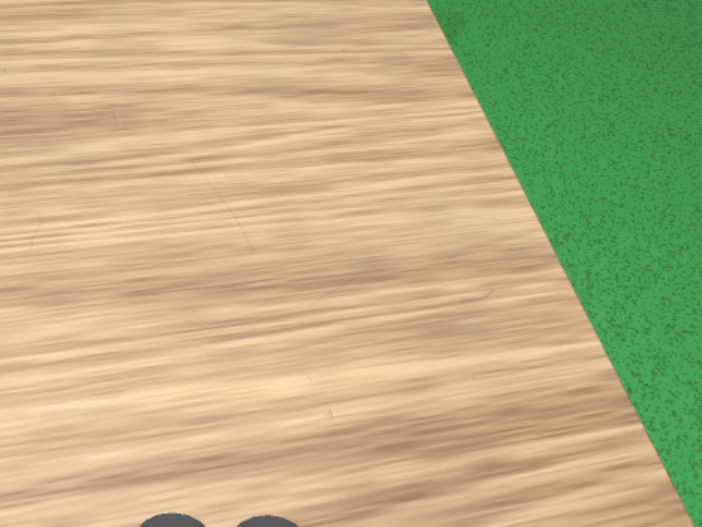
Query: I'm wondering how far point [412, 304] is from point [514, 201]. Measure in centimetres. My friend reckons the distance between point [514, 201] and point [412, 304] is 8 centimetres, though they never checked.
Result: The distance from point [514, 201] to point [412, 304] is 7 centimetres.
